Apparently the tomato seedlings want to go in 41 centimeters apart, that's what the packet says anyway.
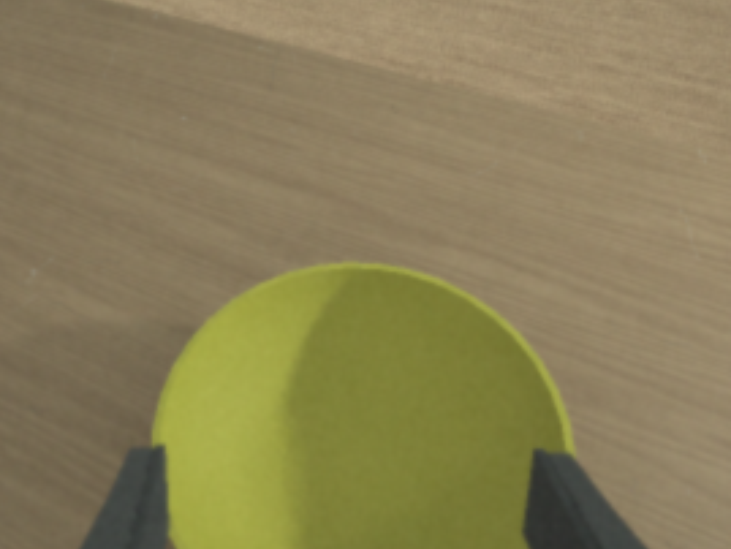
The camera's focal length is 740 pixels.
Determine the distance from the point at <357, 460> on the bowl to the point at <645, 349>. 14 centimeters
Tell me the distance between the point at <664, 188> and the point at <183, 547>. 32 centimeters
